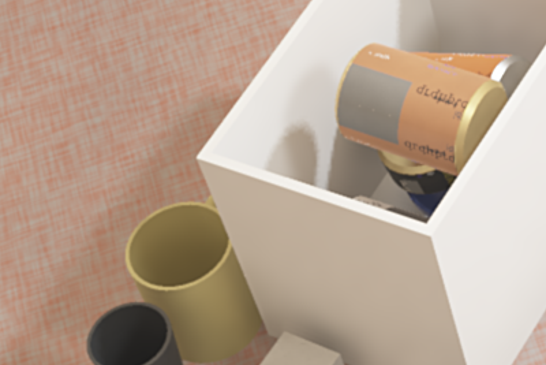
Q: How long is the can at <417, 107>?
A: 0.12 meters.
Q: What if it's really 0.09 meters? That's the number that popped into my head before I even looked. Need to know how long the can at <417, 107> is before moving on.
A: 0.12 meters.
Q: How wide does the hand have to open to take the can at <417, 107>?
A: 0.07 meters.
